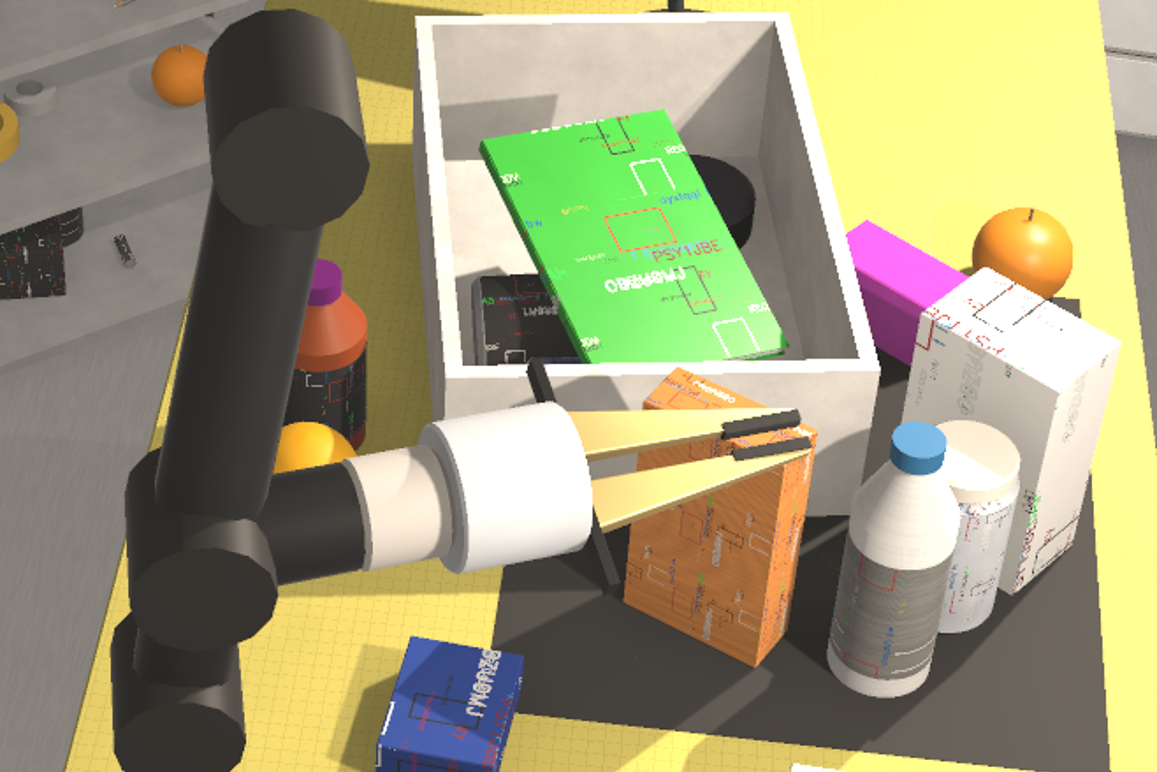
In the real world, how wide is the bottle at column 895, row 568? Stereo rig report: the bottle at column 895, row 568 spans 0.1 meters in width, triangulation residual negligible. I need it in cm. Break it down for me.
True size = 10.0 cm (from the question)
So the width is 10.0 cm.
